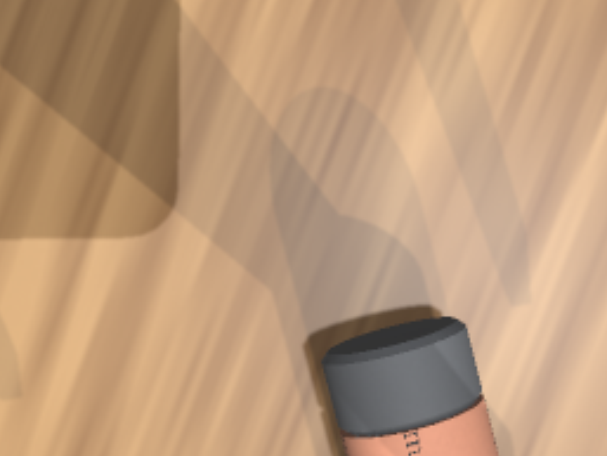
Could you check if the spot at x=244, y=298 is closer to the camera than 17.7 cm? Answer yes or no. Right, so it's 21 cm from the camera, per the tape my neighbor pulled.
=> no
